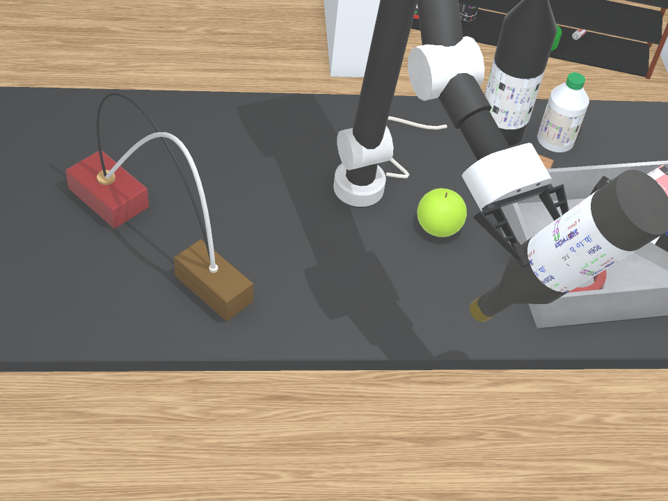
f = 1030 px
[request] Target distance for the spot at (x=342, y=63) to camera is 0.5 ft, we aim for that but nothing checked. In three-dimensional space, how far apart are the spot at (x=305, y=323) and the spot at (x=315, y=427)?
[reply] That's roughly 3.1 ft.
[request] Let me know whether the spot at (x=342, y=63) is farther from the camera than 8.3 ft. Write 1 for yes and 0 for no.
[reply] 1
